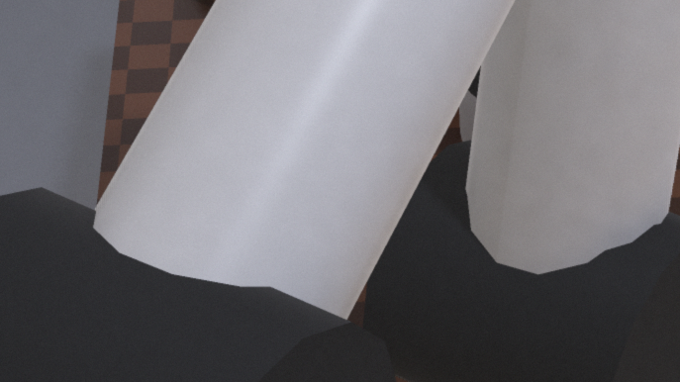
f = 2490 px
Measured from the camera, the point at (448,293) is 966 mm away.
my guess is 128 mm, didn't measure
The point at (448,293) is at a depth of 966 mm.
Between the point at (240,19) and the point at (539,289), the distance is 257 mm.
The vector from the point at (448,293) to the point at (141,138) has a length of 261 mm.
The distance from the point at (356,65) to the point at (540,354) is 259 mm.
